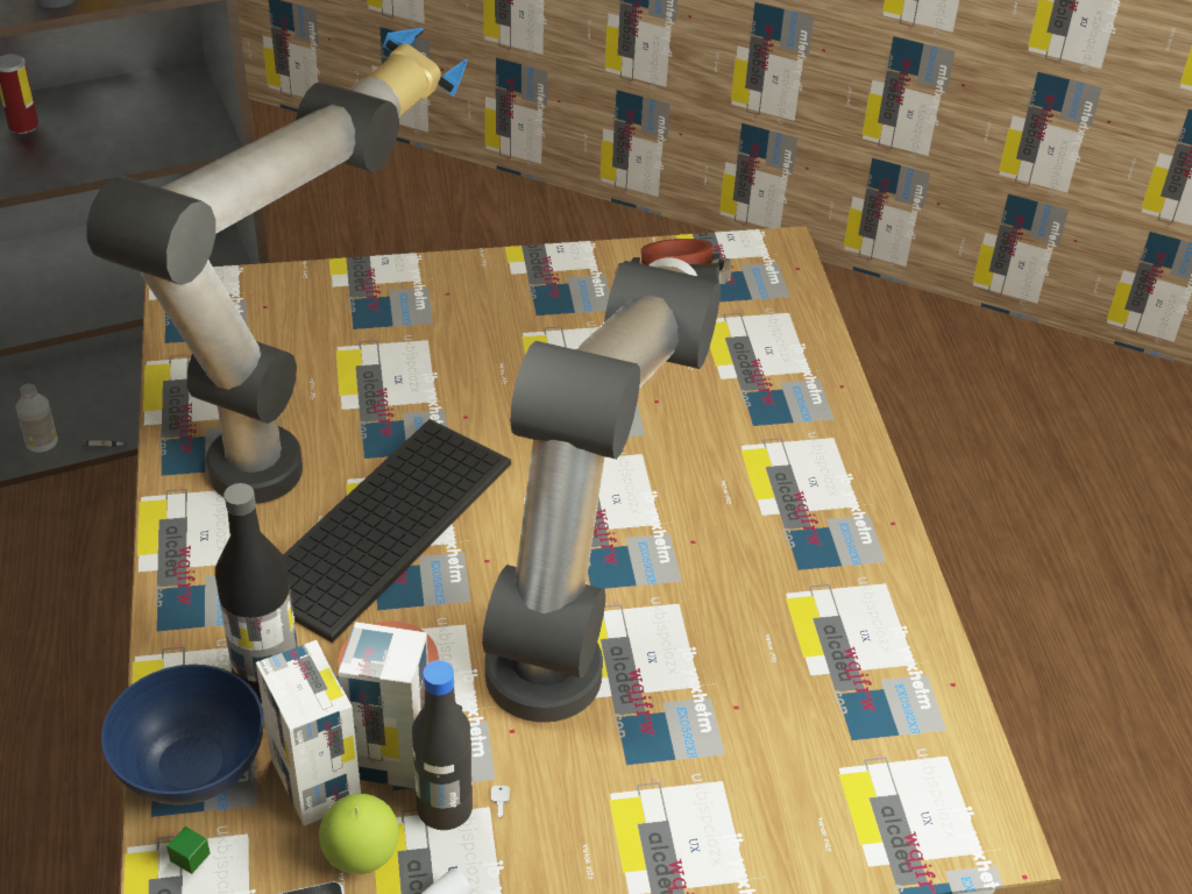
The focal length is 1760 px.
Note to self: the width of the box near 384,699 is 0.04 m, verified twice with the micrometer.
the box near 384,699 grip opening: 0.04 m.
